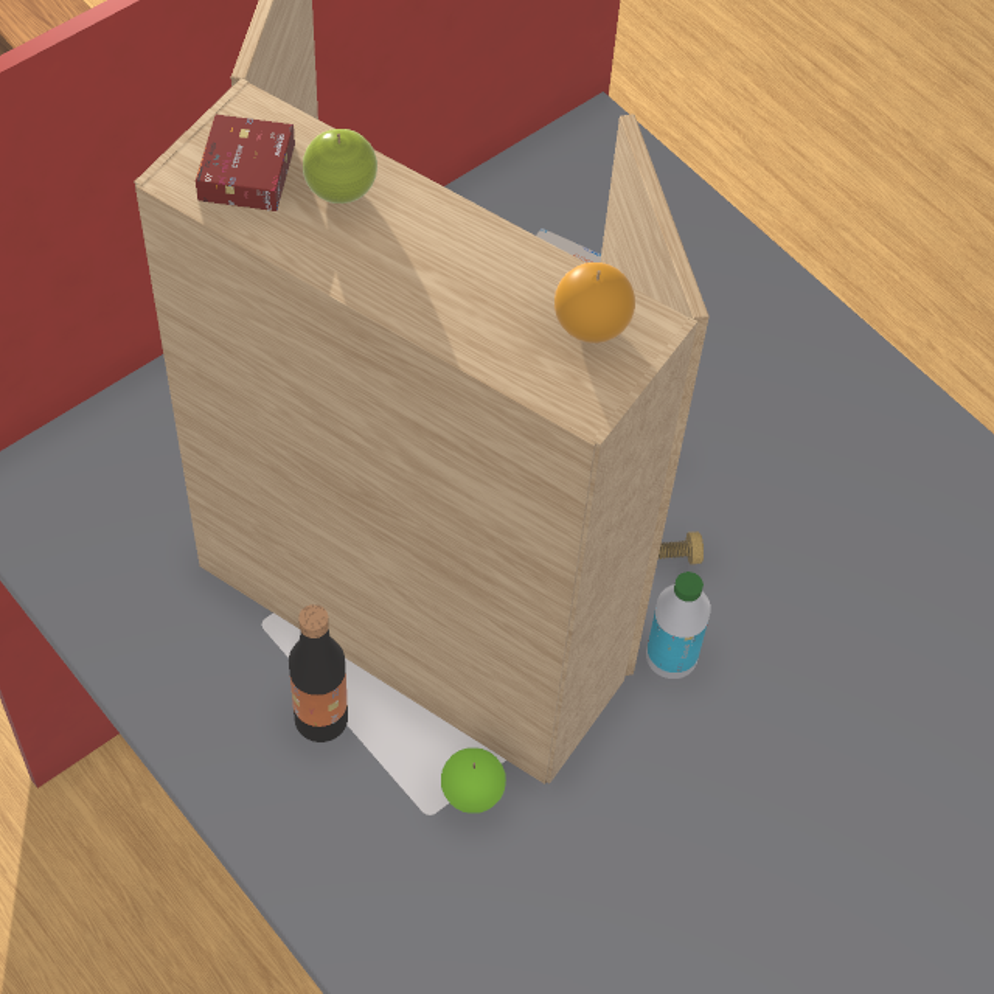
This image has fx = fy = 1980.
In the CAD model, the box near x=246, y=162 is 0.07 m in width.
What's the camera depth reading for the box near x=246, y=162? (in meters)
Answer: 1.58
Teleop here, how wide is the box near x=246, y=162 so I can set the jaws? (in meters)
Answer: 0.07
